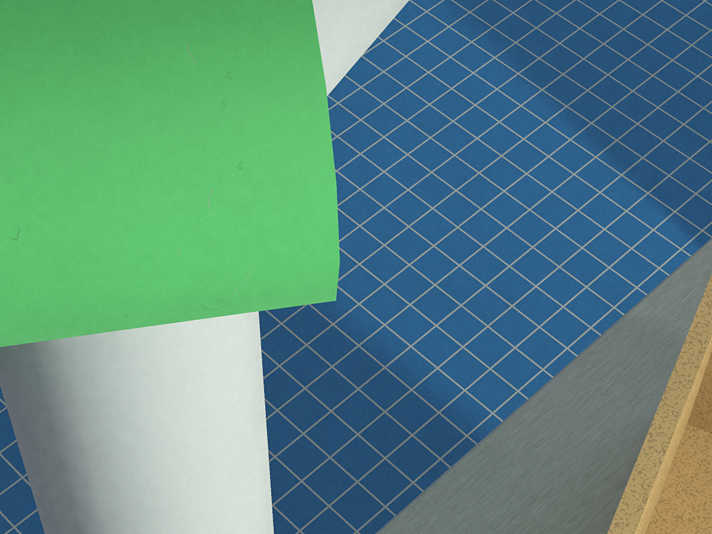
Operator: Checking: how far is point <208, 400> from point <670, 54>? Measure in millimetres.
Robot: 1738 mm
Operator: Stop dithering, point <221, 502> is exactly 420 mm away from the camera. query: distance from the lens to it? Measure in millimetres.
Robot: 420 mm
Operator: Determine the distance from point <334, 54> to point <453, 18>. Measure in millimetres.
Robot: 1698 mm
